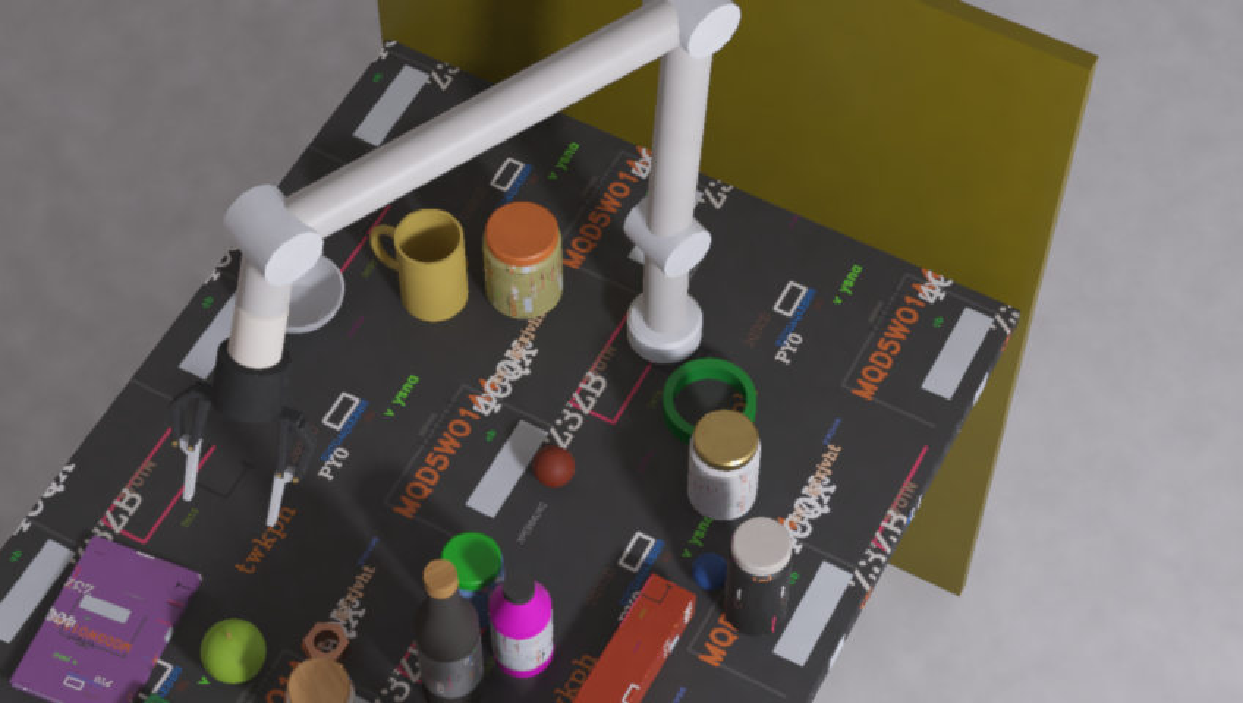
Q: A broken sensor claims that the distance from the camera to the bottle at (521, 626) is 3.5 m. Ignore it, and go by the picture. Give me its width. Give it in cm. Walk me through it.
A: Depth ~ 237.8 cm
Endpoints: (491, 626), (551, 621)
Size in pixels = sqrt((551 - 491)**2 + (626 - 621)**2) = 60 px
Focal length ~ 2540 px
True size = depth * size in pixels / focal length = 237.8 * 60 / 2540 = 5.6 cm
